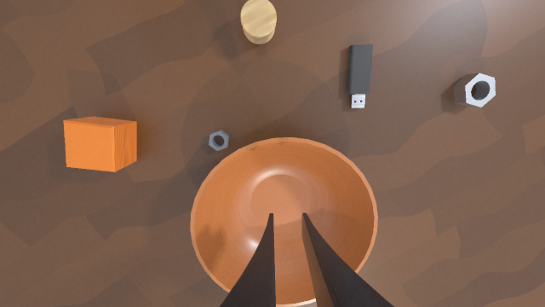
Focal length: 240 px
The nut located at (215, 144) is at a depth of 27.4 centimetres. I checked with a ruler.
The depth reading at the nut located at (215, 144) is 27.4 centimetres.
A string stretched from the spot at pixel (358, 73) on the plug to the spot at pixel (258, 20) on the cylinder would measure 11.7 centimetres.
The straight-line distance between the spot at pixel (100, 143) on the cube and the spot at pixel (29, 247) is 20.2 centimetres.
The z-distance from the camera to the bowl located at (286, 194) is 29.3 centimetres.
